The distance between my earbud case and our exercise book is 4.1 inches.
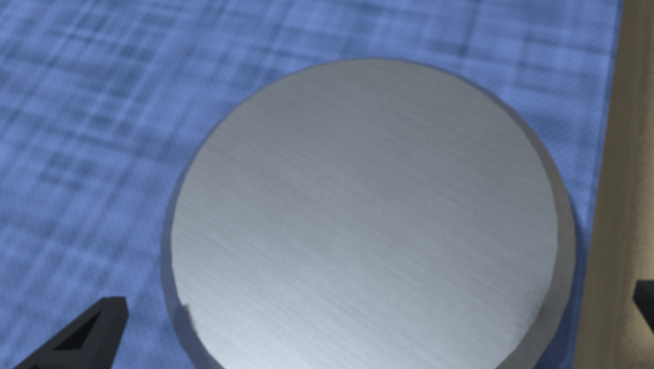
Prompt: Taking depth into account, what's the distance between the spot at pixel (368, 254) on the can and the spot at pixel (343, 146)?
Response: 1 inch

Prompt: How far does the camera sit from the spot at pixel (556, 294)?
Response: 4.2 inches

